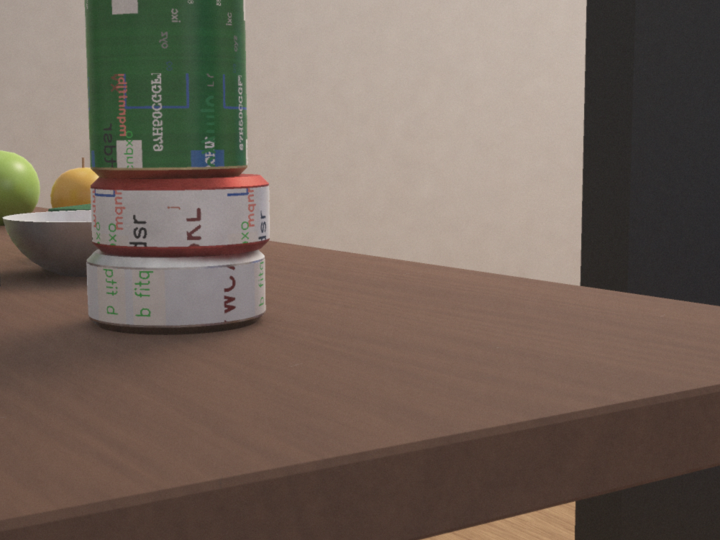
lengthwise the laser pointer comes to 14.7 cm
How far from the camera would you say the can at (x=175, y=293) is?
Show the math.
Actual size ≈ 8.2 cm
Edges: (87, 292), (264, 292)
Size in pixels = 264 - 87 = 177 px
Focal length ≈ 1120 px
Distance = focal length × actual size / size in pixels = 1120 × 8.2 / 177 = 51.9 cm
